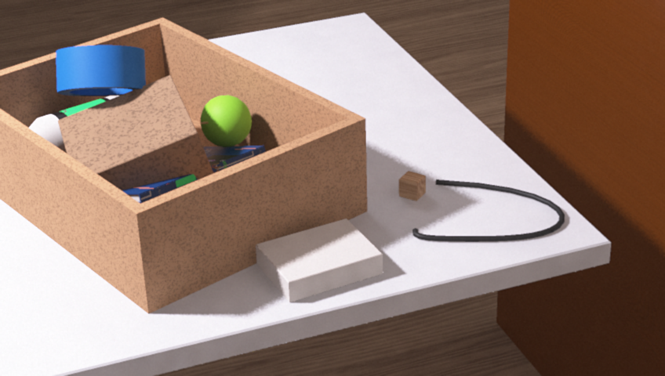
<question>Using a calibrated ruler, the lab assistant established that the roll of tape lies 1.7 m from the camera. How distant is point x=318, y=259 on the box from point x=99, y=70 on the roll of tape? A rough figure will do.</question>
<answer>About 0.4 m</answer>
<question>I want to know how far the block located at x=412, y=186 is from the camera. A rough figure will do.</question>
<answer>About 1.7 m</answer>
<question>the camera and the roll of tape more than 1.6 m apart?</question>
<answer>Yes</answer>
